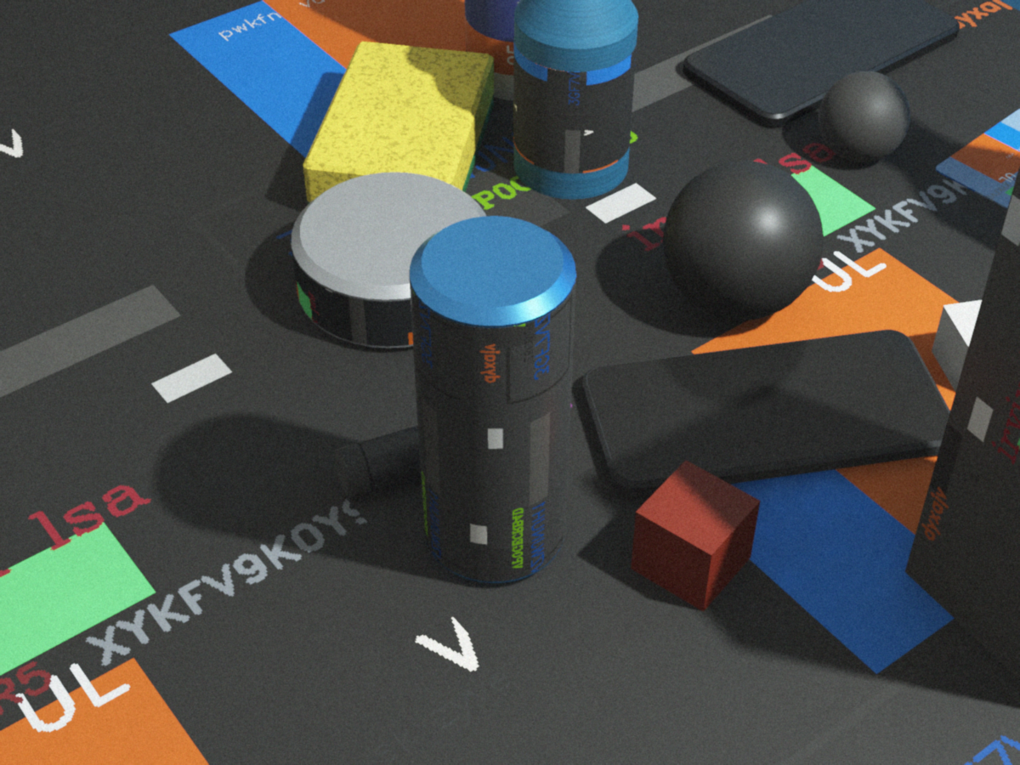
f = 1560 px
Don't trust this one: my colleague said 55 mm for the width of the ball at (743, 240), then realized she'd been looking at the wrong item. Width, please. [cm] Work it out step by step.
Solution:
Distance ≈ 64.5 cm
Edges: (663, 240), (823, 240)
Apparent size = 823 - 663 = 160 px
Physical size = distance · apparent size / focal length = 64.5 · 160 / 1560 = 6.6 cm
